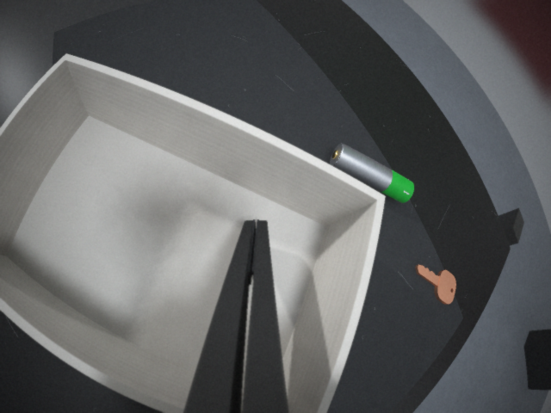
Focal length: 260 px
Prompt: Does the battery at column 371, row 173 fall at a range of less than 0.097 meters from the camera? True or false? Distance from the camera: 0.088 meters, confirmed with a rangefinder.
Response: True.

